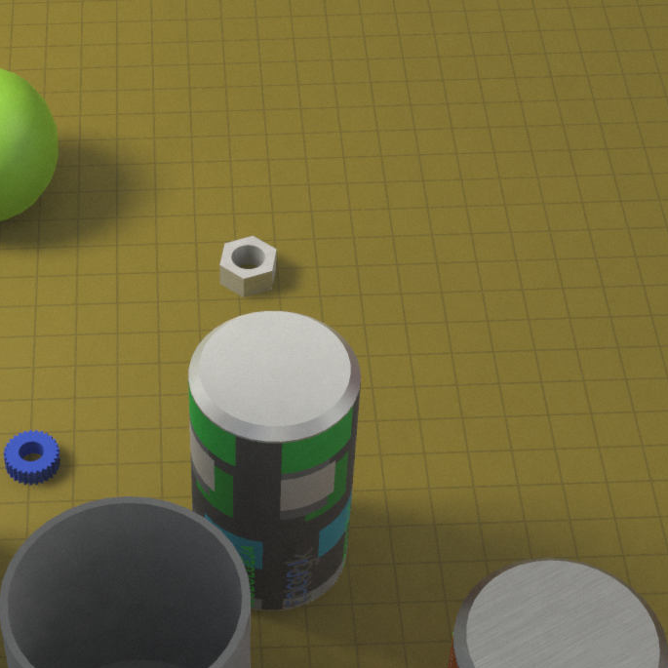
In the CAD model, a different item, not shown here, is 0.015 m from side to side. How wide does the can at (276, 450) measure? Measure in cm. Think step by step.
Depth ≈ 70.3 cm
Opposite edges: (191, 461), (354, 461)
Size in pixels = 354 - 191 = 163 px
Focal length ≈ 1800 px
Physical size = depth · size in pixels / focal length = 70.3 · 163 / 1800 = 6.4 cm
